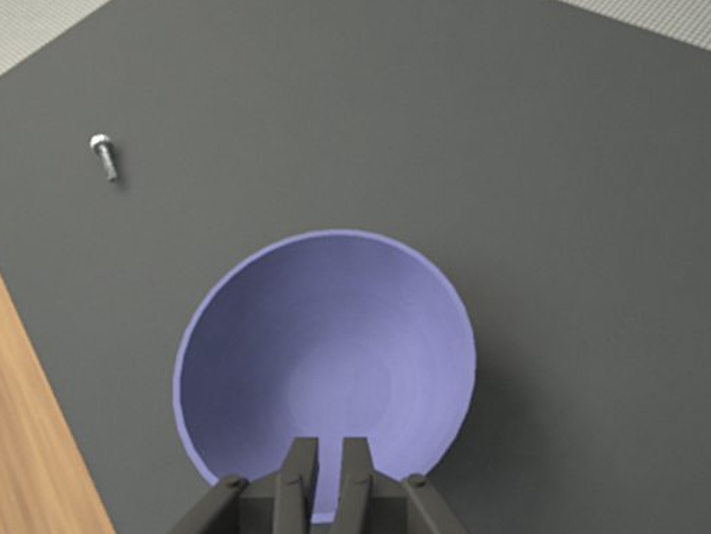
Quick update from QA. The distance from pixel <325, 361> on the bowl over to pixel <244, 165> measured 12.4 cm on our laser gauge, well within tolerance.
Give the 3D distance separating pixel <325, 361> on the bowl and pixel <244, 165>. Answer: 12.4 cm
